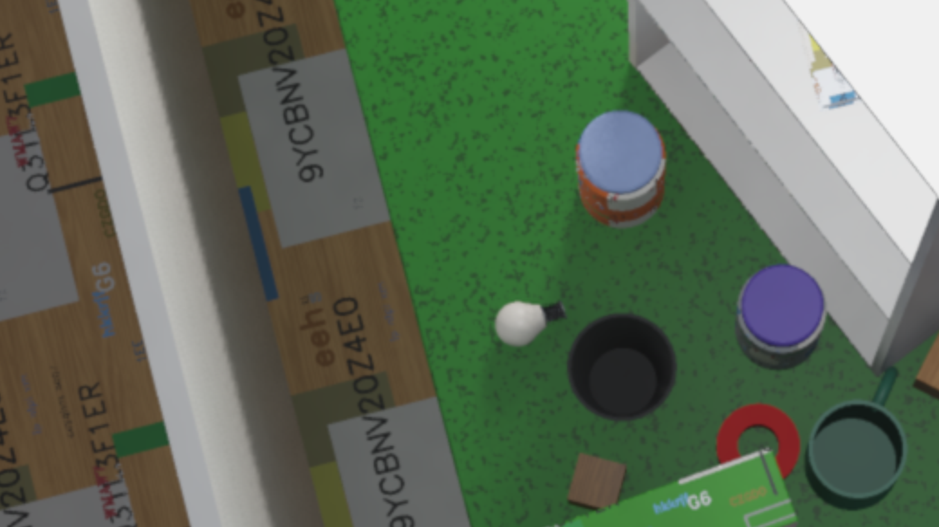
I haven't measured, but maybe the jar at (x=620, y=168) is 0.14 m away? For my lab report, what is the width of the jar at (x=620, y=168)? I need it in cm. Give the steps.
Distance from the camera ≈ 295.6 cm
Edges: (578, 168), (663, 168)
Span in the image = 663 − 578 = 85 px
Focal length ≈ 4040 px
Actual span = distance from the camera × span in the image ÷ focal length = 295.6 × 85 ÷ 4040 = 6.2 cm
